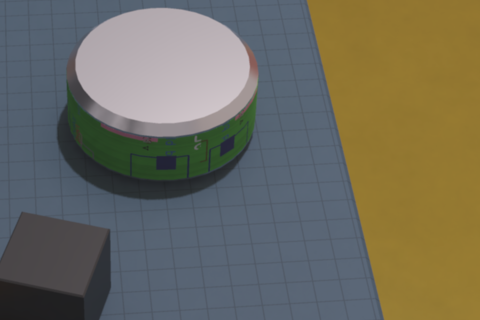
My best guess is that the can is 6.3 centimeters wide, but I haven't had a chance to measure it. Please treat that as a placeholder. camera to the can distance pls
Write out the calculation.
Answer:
Actual size ~ 8.3 cm
Edge pixels: (67, 94), (257, 94)
Size in the image = 257 - 67 = 190 px
Focal length ~ 1560 px
Distance from the camera = focal length * actual size / size in the image = 1560 * 8.3 / 190 = 68.1 cm
